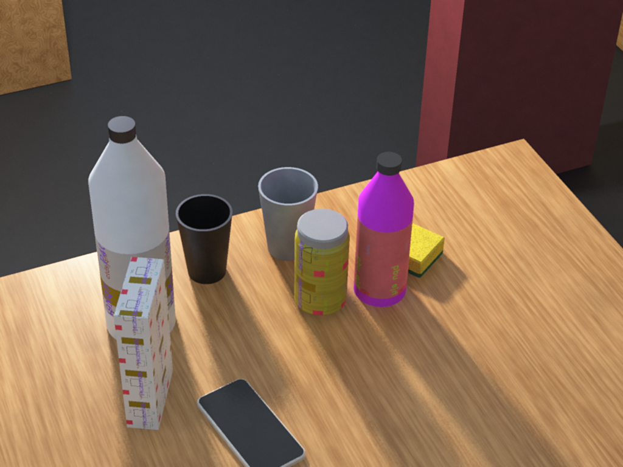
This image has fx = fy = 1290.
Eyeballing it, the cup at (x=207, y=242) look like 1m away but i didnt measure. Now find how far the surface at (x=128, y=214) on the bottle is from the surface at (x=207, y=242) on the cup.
0.2m
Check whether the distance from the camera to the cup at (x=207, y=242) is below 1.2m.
No
